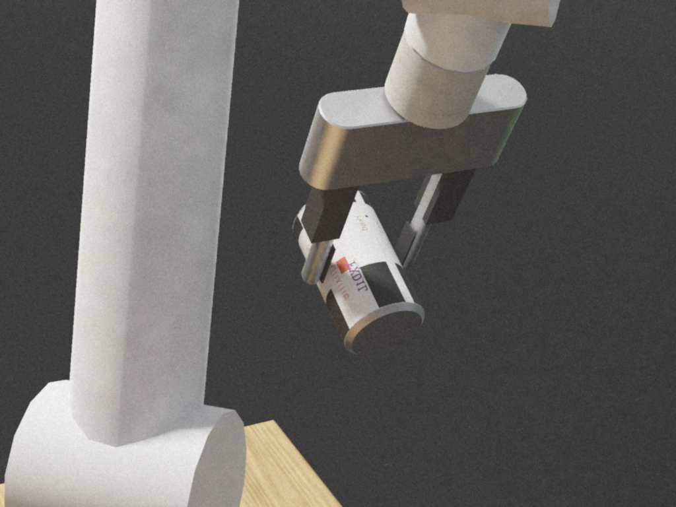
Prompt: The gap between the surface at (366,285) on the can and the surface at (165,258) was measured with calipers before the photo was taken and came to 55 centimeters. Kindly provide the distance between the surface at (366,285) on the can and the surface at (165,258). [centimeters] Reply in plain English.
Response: I get 55 centimeters.

